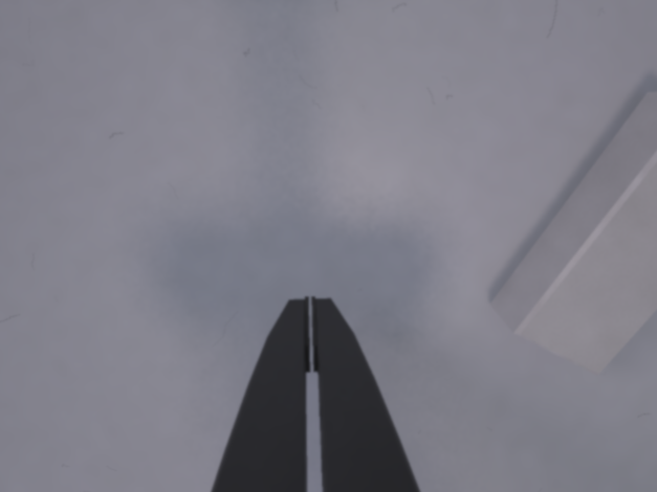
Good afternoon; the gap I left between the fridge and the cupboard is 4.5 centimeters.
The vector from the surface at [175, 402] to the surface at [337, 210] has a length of 11 centimeters.
